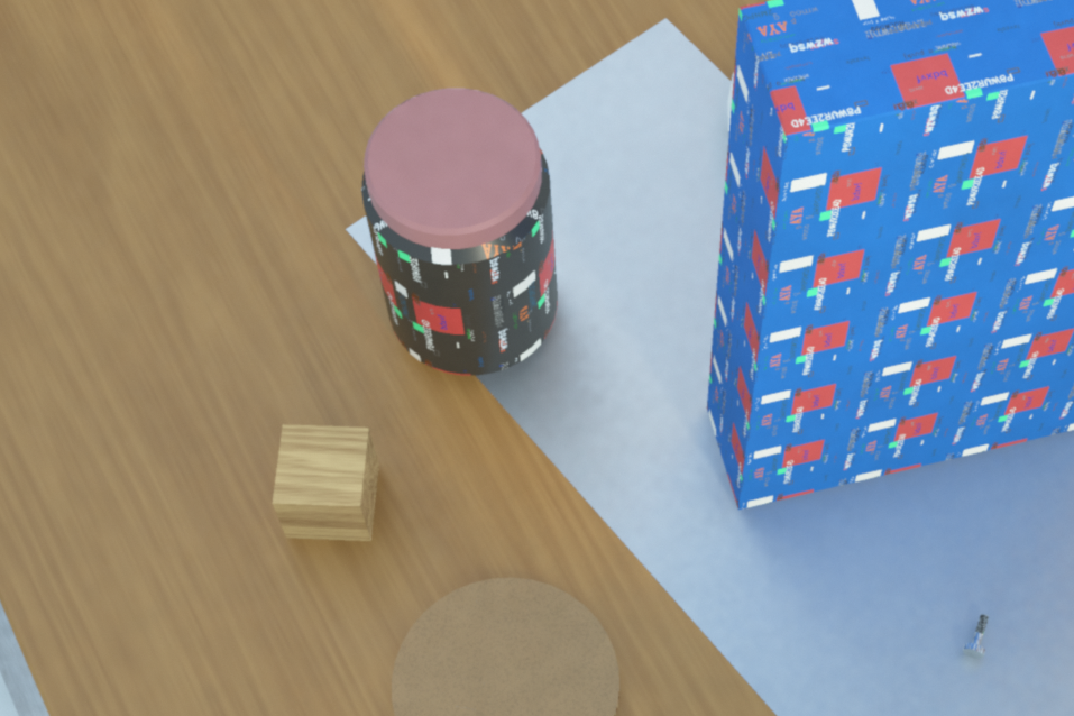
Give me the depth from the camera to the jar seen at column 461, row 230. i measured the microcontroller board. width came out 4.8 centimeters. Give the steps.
Real span ≈ 7.9 cm
Edges: (373, 245), (552, 217)
Apparent span = √((552 − 373)² + (245 − 217)²) = 181 px
Focal length ≈ 1900 px
Distance = focal length × real span ÷ apparent span = 1900 × 7.9 ÷ 181 = 82.9 cm
